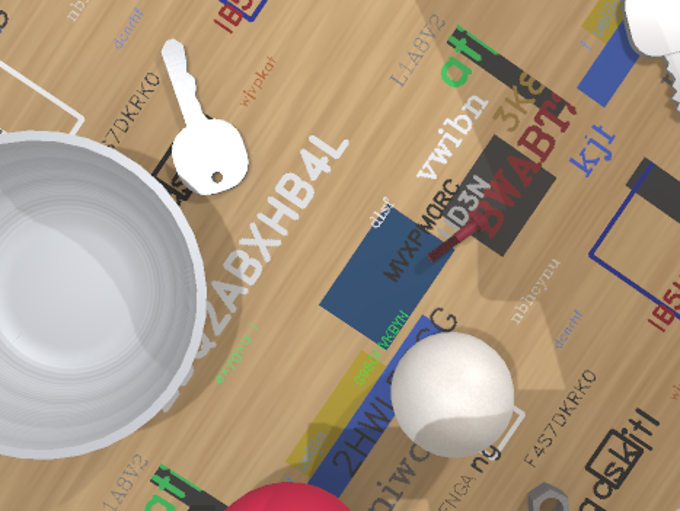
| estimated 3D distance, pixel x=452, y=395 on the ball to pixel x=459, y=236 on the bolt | 6 centimetres |
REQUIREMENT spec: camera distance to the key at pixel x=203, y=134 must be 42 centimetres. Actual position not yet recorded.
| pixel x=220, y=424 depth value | 22 centimetres |
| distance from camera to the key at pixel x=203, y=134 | 21 centimetres |
